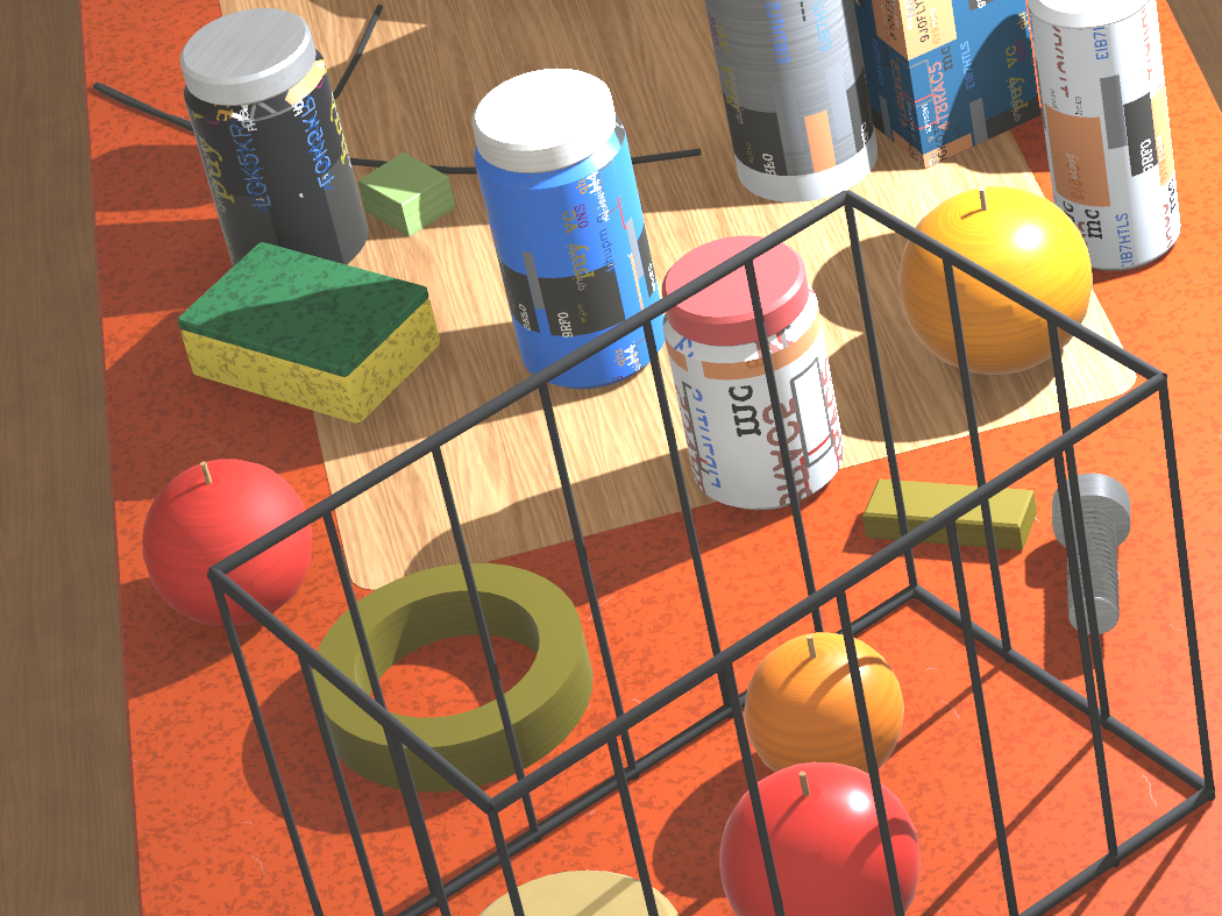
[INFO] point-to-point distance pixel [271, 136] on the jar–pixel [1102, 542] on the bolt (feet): 1.5
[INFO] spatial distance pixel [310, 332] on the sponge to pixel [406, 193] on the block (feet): 0.4
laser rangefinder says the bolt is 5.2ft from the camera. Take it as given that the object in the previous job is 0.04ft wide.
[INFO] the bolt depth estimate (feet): 5.2
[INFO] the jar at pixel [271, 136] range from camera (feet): 6
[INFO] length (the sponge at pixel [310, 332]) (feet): 0.4
